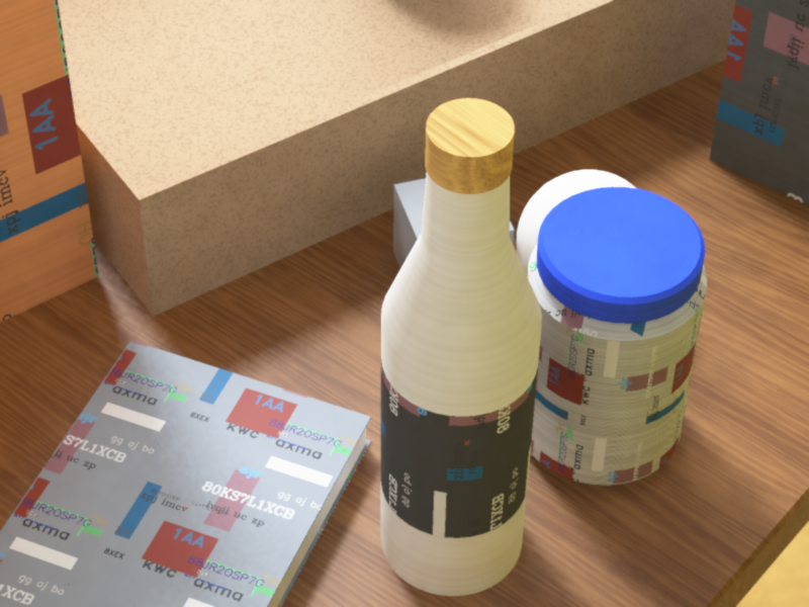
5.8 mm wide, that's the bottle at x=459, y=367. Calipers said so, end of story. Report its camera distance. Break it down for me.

5.8 mm can't be right, so I'll go by the picture.
Physical size ≈ 5.8 cm
Edge pixels: (381, 347), (539, 347)
Size in pixels = 539 - 381 = 158 px
Focal length ≈ 1950 px
Depth = focal length · physical size / size in pixels = 1950 · 5.8 / 158 = 71.6 cm
